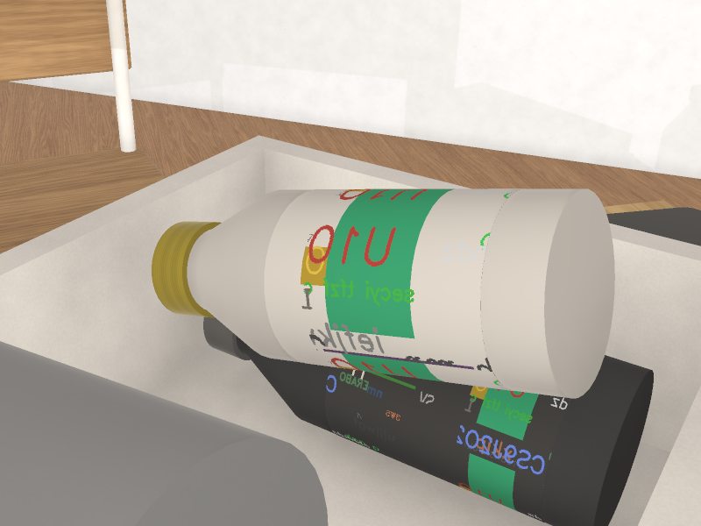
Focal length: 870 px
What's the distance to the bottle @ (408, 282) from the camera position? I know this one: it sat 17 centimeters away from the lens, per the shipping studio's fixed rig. 17 centimeters
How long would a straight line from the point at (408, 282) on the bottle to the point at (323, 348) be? 3 centimeters
